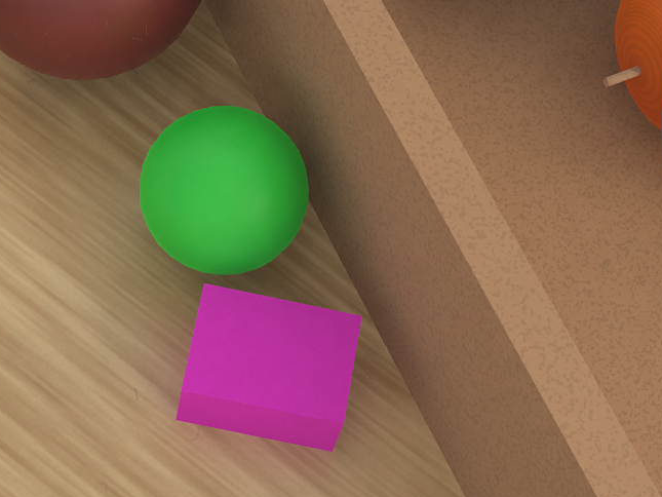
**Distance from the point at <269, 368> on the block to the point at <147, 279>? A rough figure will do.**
2in

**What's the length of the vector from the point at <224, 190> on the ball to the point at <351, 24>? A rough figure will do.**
2in

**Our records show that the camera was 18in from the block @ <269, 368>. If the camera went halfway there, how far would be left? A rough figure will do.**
9in

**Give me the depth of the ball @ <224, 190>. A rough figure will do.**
18in

